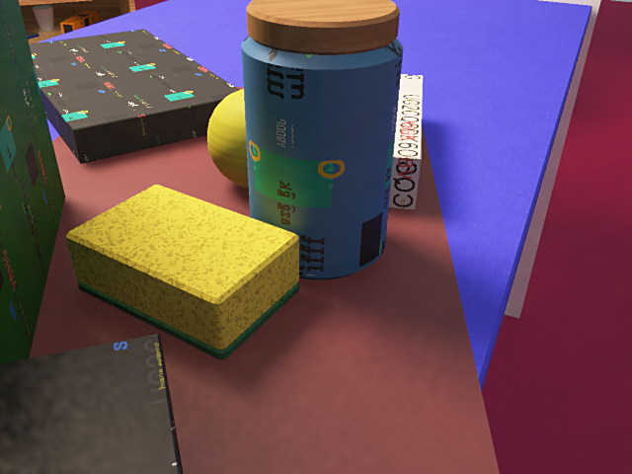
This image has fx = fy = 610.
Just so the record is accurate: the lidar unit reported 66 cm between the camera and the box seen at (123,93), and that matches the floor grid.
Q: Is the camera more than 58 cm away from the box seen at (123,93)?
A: yep
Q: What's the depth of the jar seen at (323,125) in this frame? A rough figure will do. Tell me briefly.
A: Seen from the camera, the jar seen at (323,125) lies at a depth of 37 cm.
